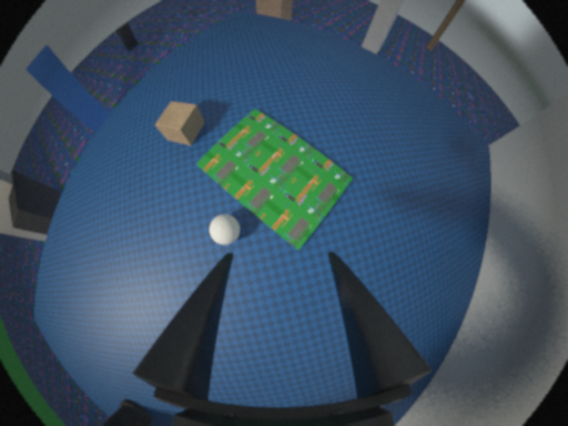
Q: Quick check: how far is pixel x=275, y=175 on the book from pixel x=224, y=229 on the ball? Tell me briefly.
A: About 12.3 cm apart.
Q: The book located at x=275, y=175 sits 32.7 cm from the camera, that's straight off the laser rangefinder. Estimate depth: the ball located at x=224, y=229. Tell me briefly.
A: 26.9 cm.
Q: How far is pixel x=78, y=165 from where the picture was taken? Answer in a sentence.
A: The camera is 31.9 cm from pixel x=78, y=165.
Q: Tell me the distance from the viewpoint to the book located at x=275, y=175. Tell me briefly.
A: Using the given value, 32.7 cm.
